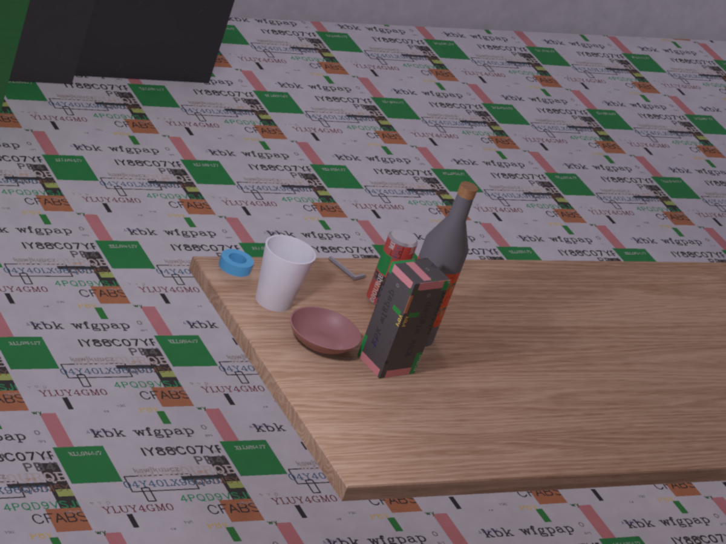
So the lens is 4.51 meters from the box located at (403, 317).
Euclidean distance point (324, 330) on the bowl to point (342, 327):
0.04 meters
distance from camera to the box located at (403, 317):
4.51 meters
